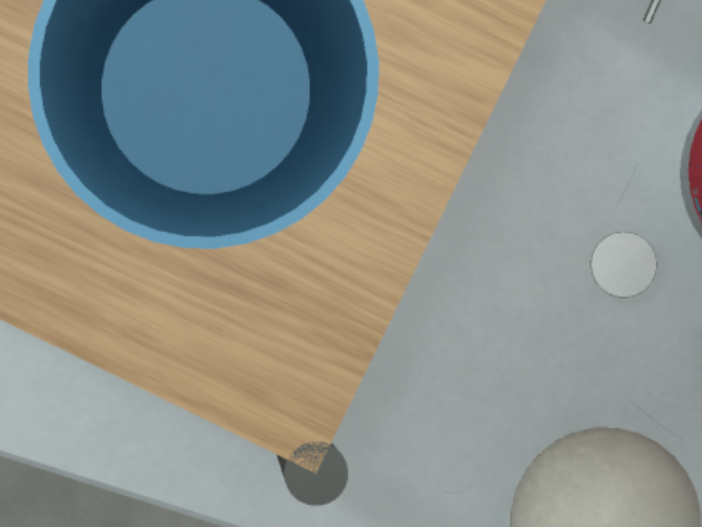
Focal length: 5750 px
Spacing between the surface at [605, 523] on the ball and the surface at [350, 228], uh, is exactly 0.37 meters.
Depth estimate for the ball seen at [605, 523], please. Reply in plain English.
In camera coordinates, the ball seen at [605, 523] has a depth of 1.63 meters.
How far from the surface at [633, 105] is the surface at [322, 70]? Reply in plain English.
The segment joining the surface at [322, 70] and the surface at [633, 105] has a length of 0.44 meters.
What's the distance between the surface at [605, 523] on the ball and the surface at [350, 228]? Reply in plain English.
The surface at [605, 523] on the ball and the surface at [350, 228] are 0.37 meters apart.
